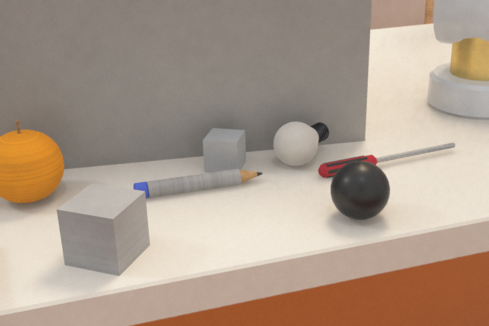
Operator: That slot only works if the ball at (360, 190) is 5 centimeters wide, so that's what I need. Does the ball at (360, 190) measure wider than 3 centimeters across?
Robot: yes
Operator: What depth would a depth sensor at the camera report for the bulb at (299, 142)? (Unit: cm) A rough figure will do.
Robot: 58 centimeters
